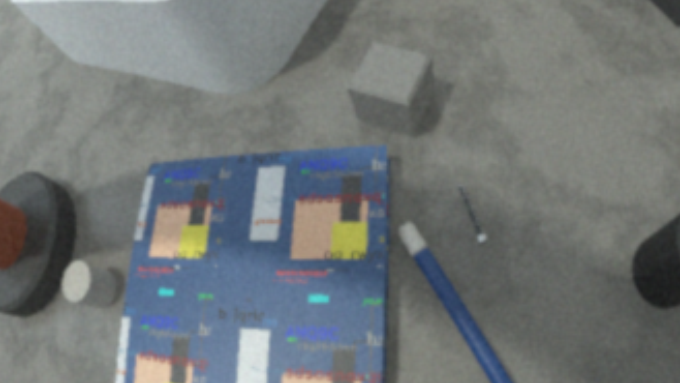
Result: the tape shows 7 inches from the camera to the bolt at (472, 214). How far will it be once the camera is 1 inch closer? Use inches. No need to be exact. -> 6 inches
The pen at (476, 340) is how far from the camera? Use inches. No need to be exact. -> 6 inches
